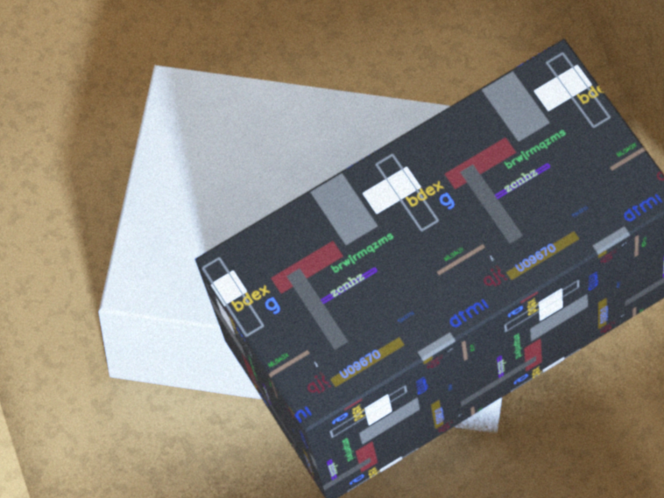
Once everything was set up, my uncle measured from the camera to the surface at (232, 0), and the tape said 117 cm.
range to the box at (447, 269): 95 cm.
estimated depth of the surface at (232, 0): 117 cm.
